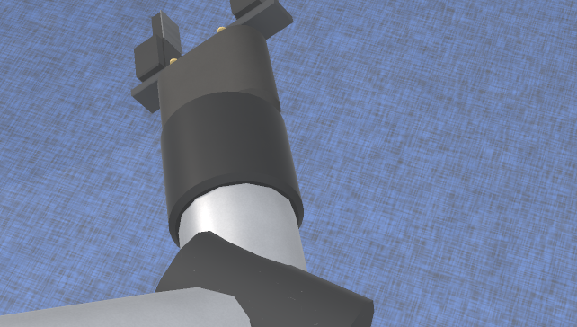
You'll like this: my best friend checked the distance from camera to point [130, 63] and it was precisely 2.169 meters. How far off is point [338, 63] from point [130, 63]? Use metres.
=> Straight line: 0.414 meters.
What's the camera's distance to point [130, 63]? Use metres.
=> That's 2.169 meters.
